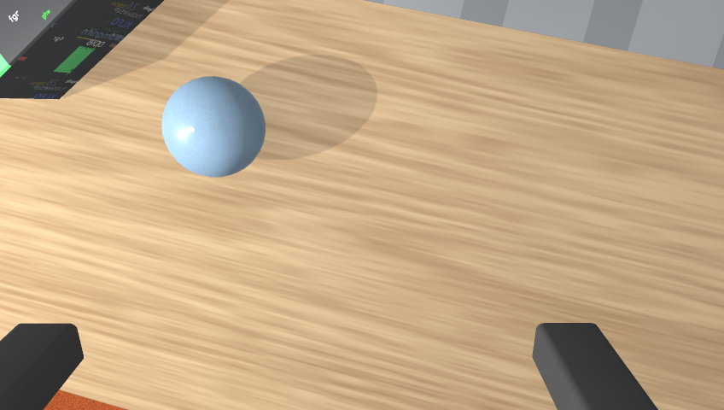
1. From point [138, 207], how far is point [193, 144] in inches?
3
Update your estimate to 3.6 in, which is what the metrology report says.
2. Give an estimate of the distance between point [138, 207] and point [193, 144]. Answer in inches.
3.6
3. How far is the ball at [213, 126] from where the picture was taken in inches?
9.7
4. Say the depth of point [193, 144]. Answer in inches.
9.8
